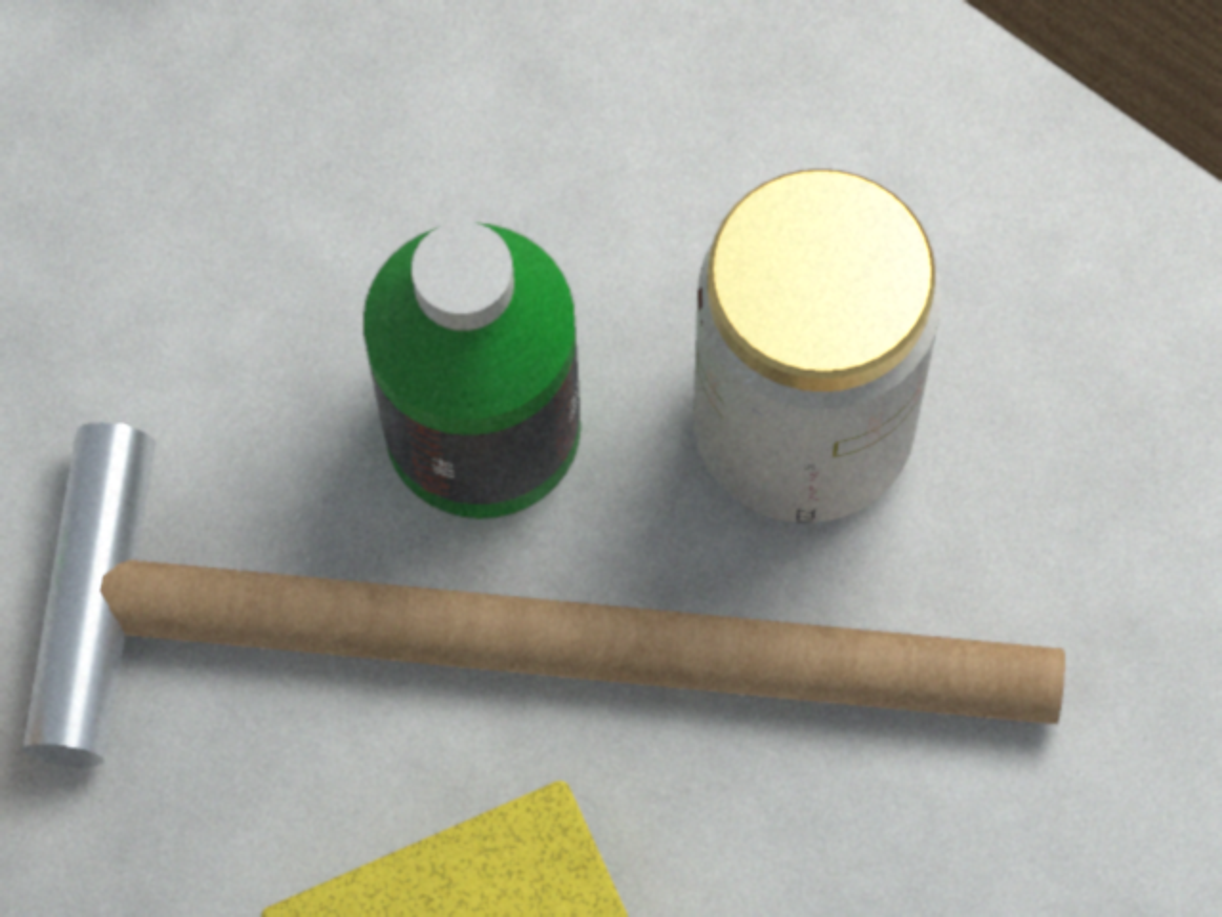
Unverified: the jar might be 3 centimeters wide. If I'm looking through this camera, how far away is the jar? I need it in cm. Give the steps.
Physical size ≈ 7.3 cm
Edge pixels: (695, 340), (933, 351)
Size in the image = √((933 - 695)² + (351 - 340)²) = 238 px
Focal length ≈ 3420 px
Distance = focal length × physical size / size in the image = 3420 × 7.3 / 238 = 104.9 cm
